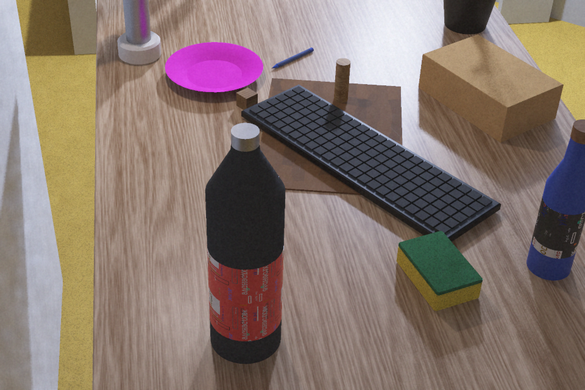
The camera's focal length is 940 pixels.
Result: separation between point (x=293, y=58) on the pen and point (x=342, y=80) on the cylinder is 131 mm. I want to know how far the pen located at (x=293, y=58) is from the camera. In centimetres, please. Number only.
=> 133.6
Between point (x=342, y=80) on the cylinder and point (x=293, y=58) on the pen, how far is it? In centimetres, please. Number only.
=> 13.1
